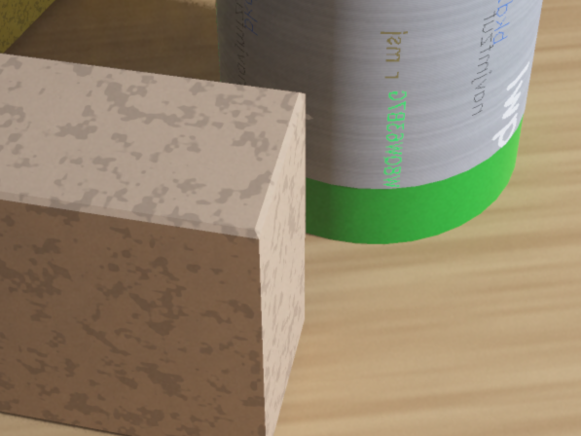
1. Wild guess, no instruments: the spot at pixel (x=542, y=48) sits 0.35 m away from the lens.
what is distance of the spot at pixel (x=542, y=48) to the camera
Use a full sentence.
The spot at pixel (x=542, y=48) has a depth from the camera of 0.29 m.
